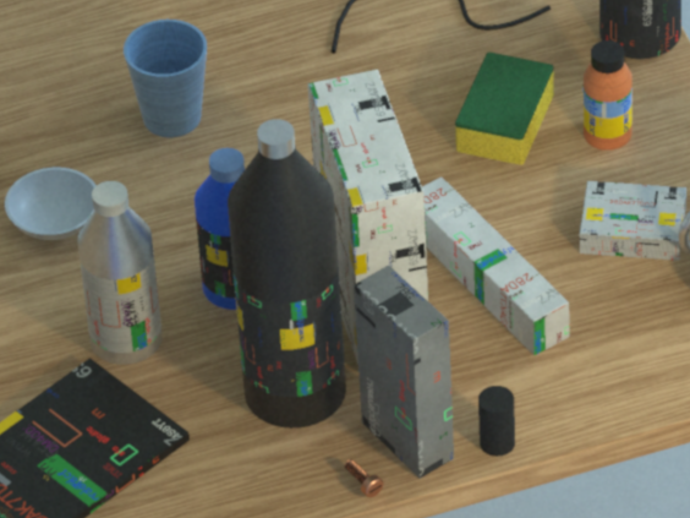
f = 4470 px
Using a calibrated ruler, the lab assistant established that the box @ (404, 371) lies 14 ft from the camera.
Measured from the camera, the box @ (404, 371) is 14 ft away.
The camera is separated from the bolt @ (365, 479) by 14 ft.
